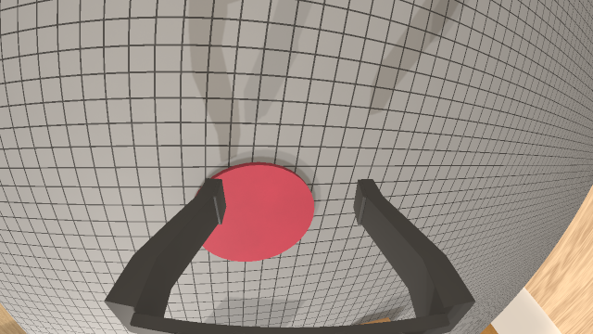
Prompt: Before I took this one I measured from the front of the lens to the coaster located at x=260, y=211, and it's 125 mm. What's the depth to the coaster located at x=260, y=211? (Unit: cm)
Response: 12.5 cm.

